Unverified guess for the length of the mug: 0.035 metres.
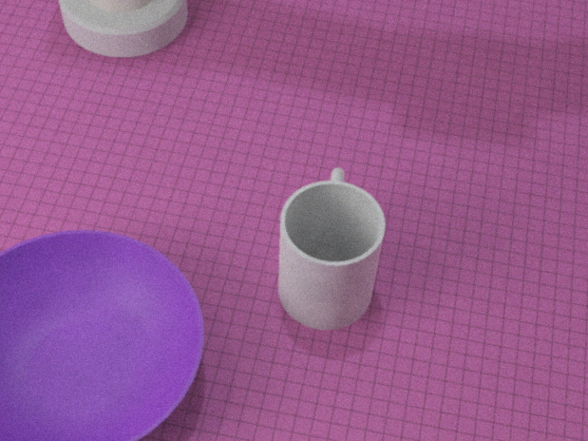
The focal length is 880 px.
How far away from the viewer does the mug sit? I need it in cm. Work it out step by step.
Actual size: about 12.3 cm
Endpoints: (328, 329), (334, 170)
Size in pixels = sqrt((334 - 328)^2 + (329 - 170)^2) = 159 px
Depth = focal length * actual size / size in pixels = 880 * 12.3 / 159 = 68.1 cm
